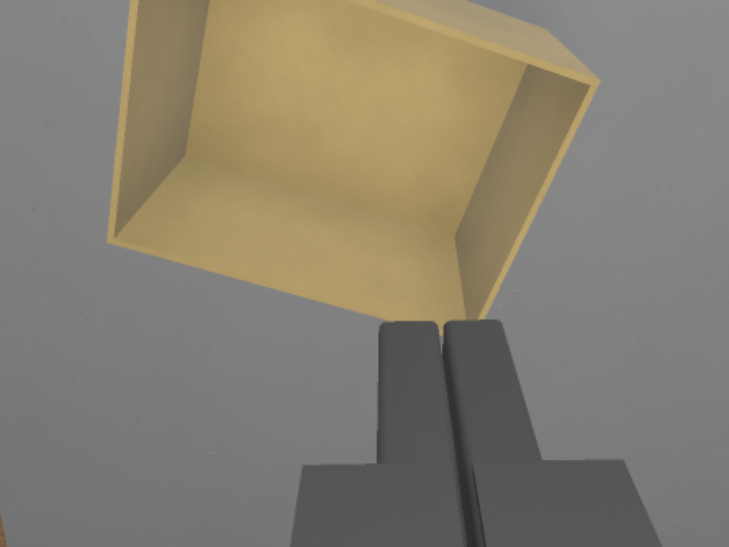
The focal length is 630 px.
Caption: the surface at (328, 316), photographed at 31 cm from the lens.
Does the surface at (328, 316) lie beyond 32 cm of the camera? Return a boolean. false
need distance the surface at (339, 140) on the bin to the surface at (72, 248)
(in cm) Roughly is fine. 14
